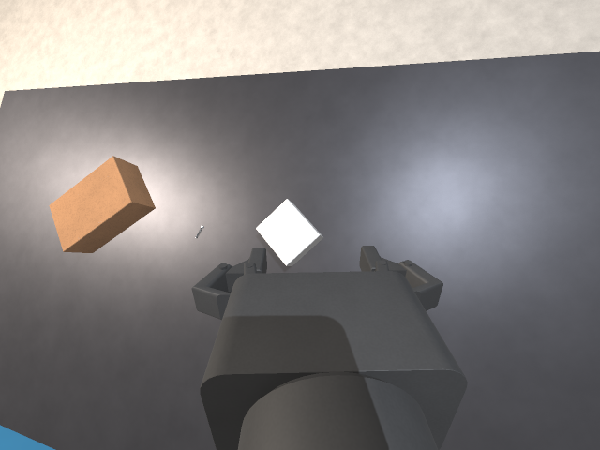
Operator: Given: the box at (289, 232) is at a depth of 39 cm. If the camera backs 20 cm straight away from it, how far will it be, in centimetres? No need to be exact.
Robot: 59 cm.
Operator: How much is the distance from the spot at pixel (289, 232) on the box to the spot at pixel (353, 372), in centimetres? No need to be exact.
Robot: Around 32 cm.
